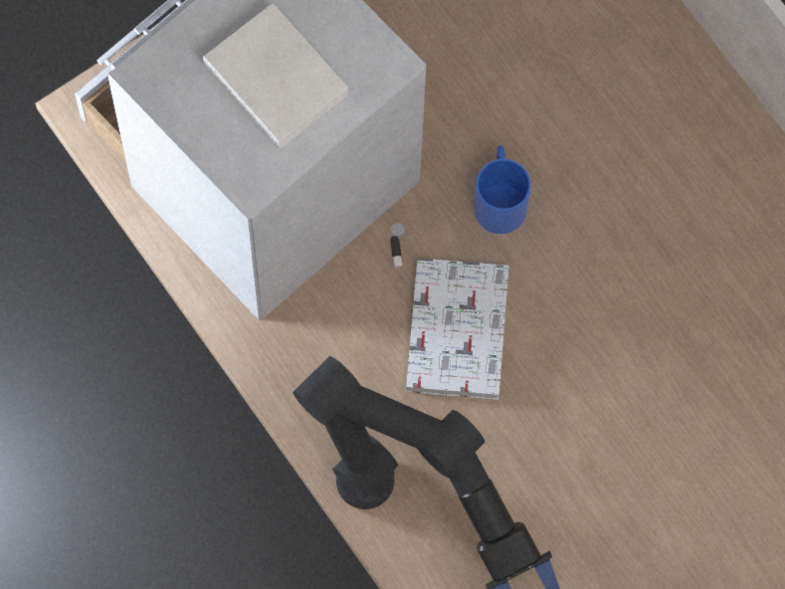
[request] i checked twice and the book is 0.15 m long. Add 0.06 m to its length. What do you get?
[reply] 0.21 m
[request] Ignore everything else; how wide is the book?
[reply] 0.1 m
